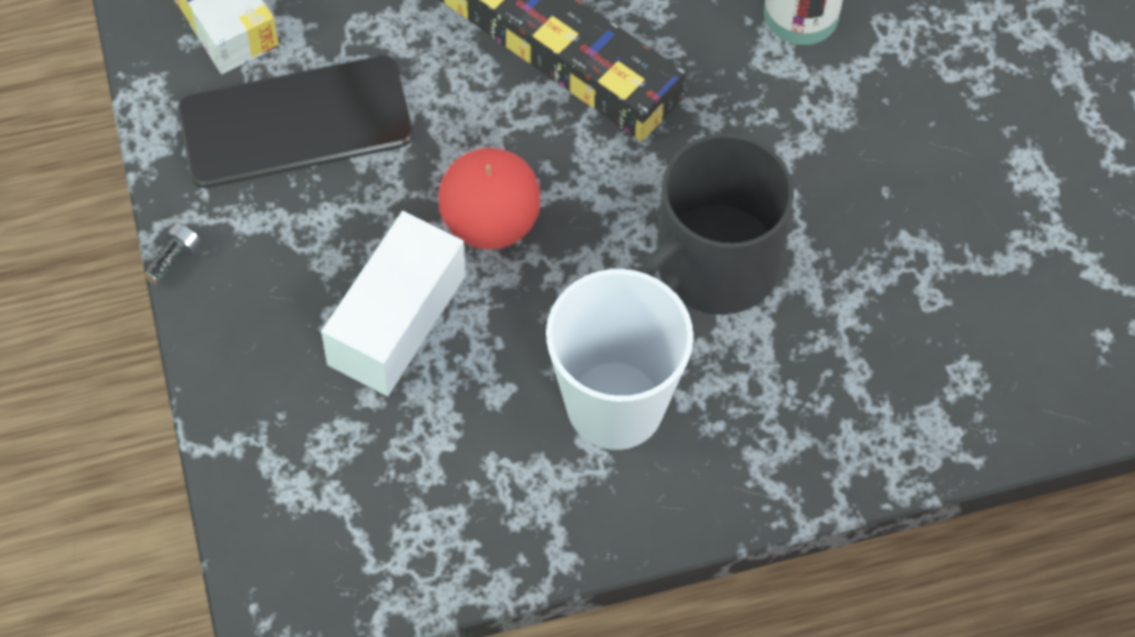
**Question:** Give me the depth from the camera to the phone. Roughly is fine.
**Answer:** 1.6 m

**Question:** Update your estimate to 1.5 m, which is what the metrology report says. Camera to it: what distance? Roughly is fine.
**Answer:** 1.5 m

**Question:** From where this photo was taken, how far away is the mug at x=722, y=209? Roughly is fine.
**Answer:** 1.5 m

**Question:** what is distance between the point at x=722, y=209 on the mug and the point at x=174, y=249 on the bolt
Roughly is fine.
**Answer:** 0.3 m

